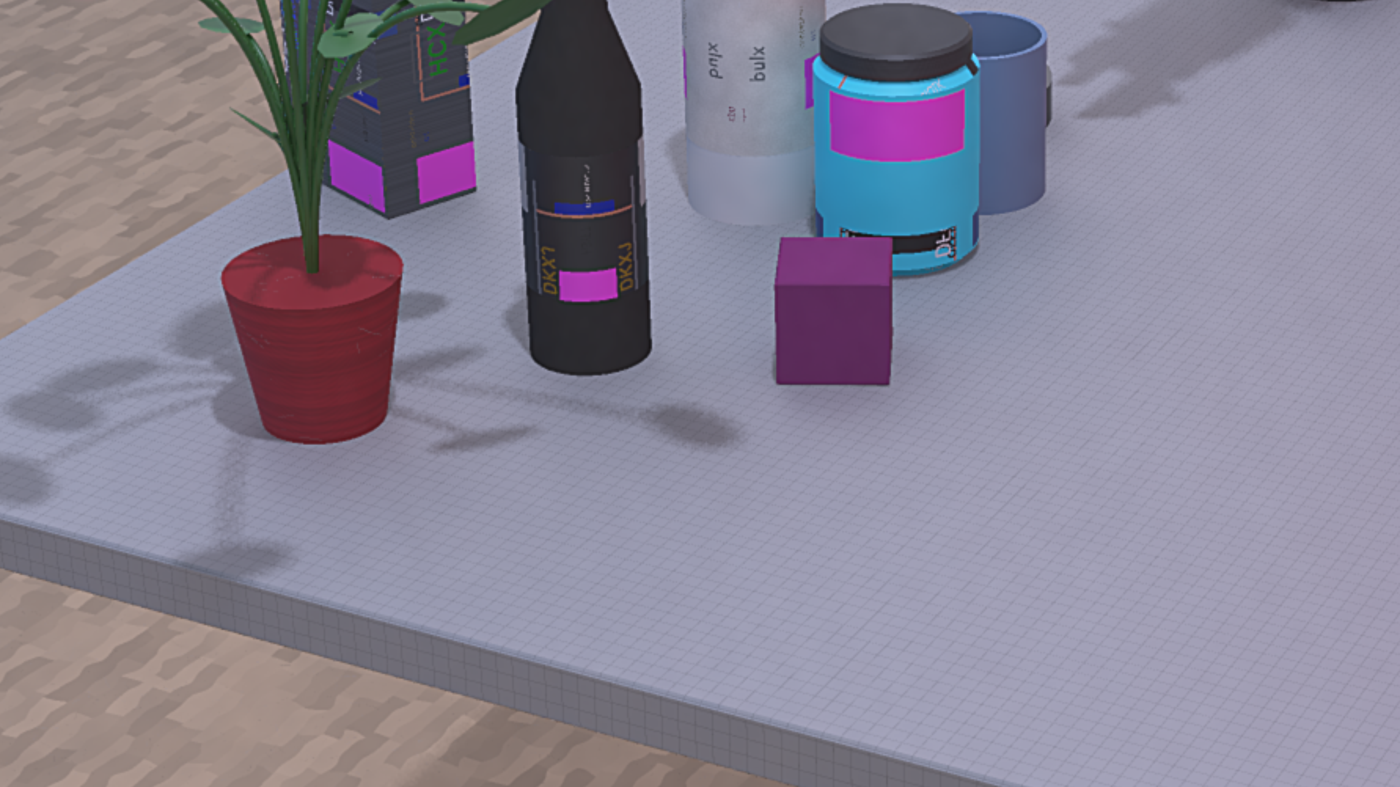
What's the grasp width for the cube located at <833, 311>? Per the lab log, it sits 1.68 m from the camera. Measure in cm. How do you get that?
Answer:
Distance from the camera: about 168.0 cm (from the question)
Opposite edges: (775, 311), (891, 311)
Apparent span = 891 - 775 = 116 px
Focal length: about 3530 px
Actual span = distance from the camera * apparent span / focal length = 168.0 * 116 / 3530 = 5.5 cm
